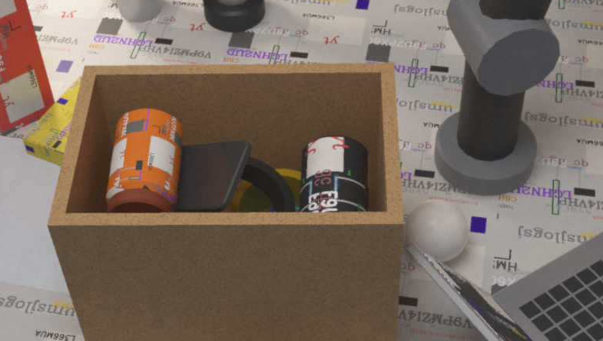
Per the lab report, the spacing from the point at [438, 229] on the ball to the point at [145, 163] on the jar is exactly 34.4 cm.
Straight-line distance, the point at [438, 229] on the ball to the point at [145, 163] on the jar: 34.4 cm.
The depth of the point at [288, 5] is 155.9 cm.
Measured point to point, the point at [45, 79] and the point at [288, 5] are 38.3 cm apart.
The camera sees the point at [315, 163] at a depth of 109.6 cm.
